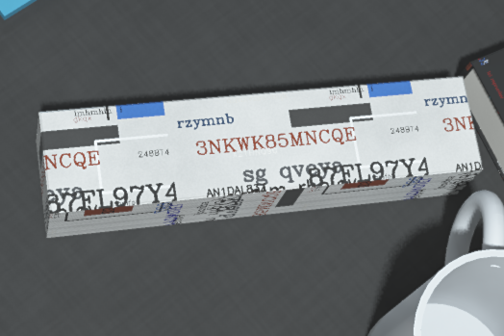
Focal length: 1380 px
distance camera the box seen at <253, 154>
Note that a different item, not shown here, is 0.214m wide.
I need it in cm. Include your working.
True span: about 5.7 cm
Edges: (252, 95), (265, 214)
Span in pixels = sqrt((265 - 252)^2 + (214 - 95)^2) = 120 px
Distance from the camera = focal length * true span / span in pixels = 1380 * 5.7 / 120 = 65.5 cm
